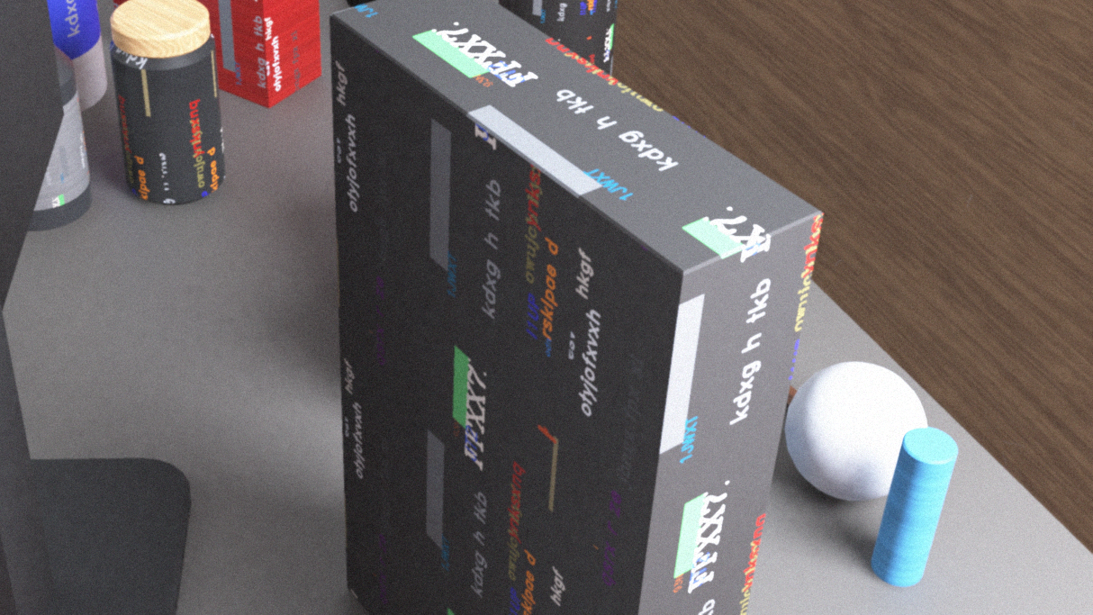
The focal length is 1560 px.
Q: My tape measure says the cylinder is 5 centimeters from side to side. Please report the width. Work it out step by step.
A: Physical size ≈ 5.0 cm, as given
Answer: 5.0 cm
